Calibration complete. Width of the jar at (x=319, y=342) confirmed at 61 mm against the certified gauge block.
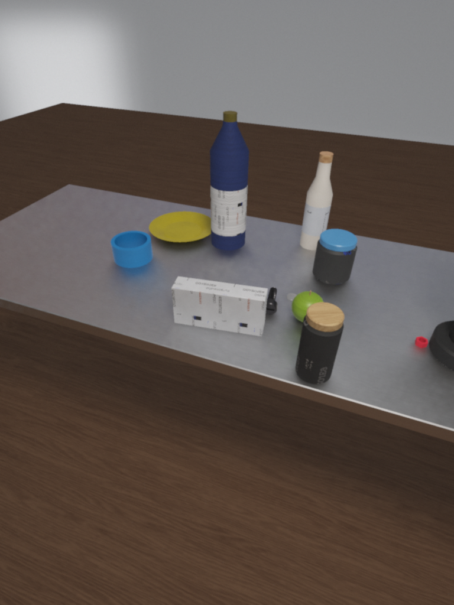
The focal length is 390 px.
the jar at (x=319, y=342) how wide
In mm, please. 61
